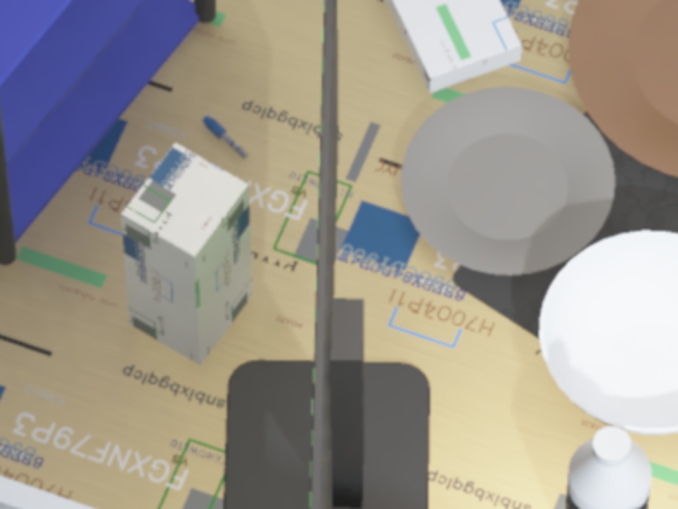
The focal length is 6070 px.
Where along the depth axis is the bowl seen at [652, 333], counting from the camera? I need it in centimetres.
~510 cm
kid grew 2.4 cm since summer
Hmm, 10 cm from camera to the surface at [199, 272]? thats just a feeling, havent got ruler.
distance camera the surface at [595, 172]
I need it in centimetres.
~516 cm
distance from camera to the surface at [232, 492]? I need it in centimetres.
~502 cm
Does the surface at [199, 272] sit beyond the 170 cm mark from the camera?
yes
